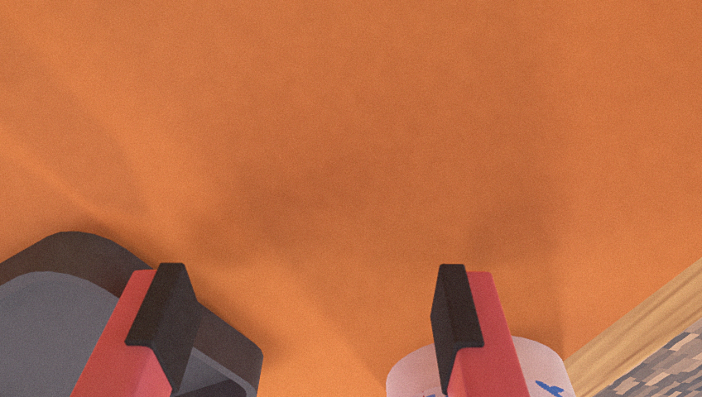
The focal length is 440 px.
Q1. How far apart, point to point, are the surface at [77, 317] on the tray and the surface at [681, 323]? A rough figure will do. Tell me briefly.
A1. They're about 20 centimeters apart.

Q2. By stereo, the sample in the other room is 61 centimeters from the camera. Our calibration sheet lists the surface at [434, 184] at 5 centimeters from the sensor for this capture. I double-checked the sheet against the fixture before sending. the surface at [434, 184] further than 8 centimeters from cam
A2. No

